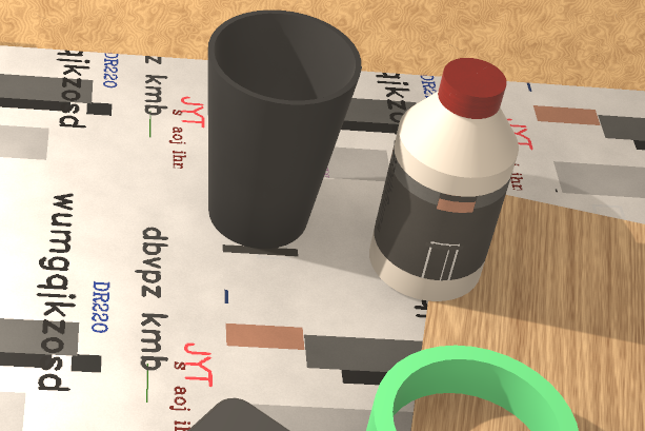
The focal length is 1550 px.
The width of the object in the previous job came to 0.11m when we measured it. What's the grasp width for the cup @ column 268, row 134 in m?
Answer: 0.065
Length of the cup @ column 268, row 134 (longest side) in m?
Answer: 0.12
